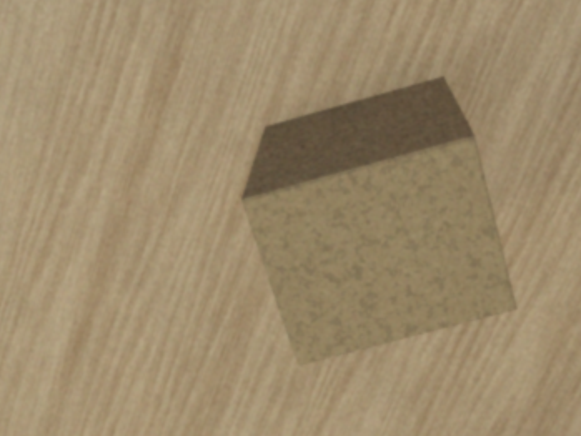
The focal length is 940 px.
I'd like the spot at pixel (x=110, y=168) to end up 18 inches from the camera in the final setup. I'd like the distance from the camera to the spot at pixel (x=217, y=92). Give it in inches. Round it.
13 inches
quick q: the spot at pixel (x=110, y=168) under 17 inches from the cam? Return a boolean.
true
